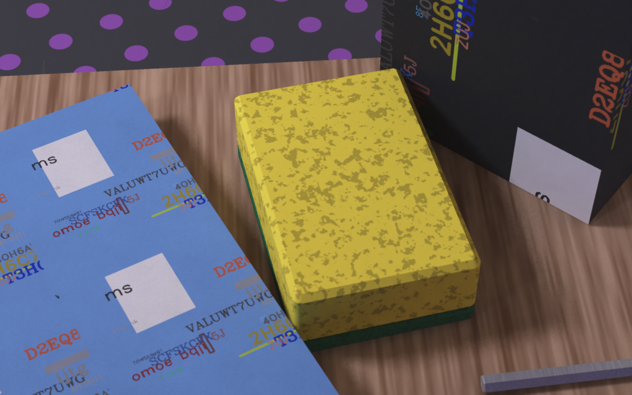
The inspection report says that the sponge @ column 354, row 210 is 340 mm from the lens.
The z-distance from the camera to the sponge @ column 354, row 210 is 340 mm.
